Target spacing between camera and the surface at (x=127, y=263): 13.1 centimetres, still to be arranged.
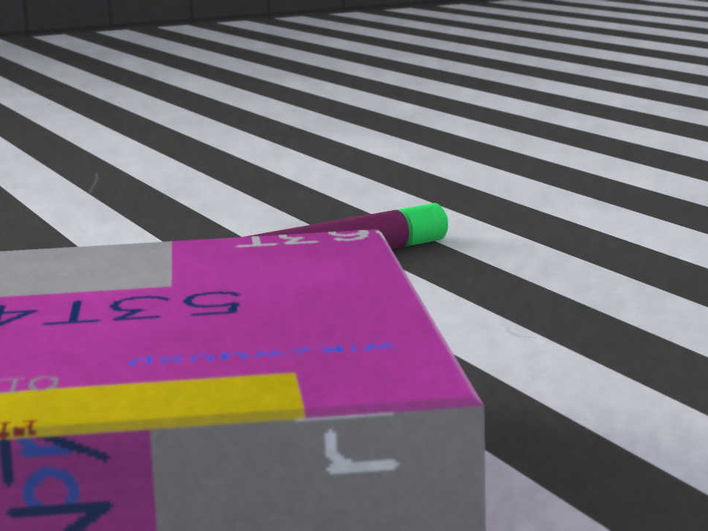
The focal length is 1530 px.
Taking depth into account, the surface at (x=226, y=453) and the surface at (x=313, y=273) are 5.5 centimetres apart.
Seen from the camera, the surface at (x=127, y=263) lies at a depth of 21.1 centimetres.
